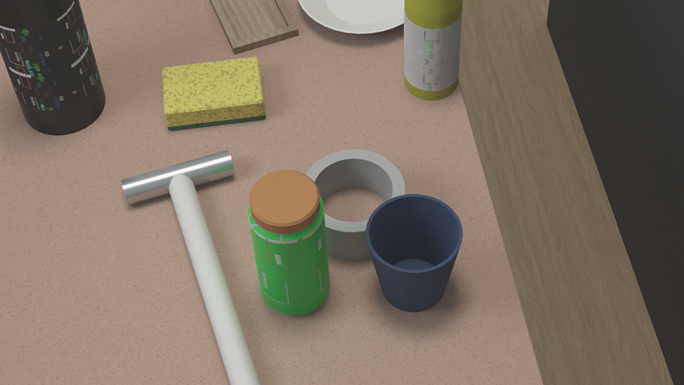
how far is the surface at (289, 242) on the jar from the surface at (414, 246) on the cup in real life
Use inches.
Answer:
6.4
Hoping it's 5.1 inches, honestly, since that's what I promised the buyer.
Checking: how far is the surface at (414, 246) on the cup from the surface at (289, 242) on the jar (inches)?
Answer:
6.4
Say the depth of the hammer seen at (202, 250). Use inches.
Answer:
46
